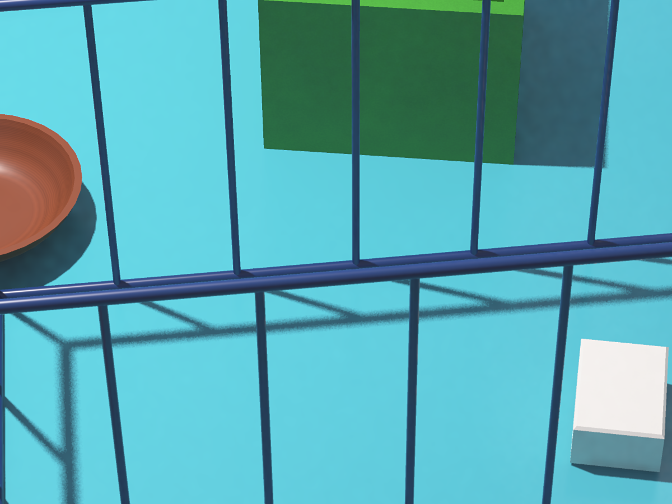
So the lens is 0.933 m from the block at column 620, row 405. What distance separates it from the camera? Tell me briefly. Based on your figure, 0.933 m.
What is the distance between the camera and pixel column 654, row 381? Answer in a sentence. It's 0.943 m away.
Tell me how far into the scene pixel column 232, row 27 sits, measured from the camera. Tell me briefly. 1.168 m.
